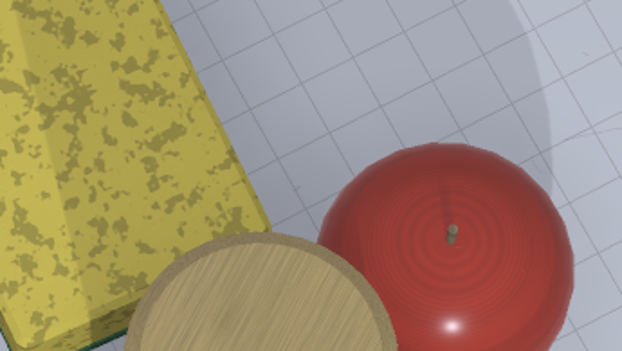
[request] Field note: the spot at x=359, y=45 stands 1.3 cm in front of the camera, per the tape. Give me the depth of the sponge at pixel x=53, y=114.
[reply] 1.213 m
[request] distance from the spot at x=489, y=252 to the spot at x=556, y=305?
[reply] 0.026 m
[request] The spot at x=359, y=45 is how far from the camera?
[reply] About 1.256 m, going by the photo. Is 1.3 cm a typo?
